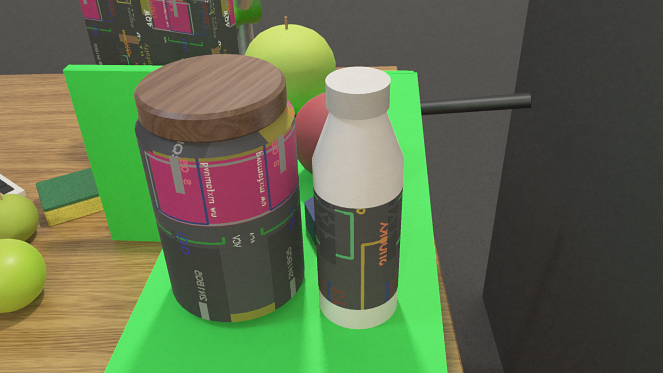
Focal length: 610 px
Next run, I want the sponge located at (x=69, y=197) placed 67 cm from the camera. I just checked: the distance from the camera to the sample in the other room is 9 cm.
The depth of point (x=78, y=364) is 63 cm.
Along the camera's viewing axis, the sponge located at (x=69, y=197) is 82 cm out.
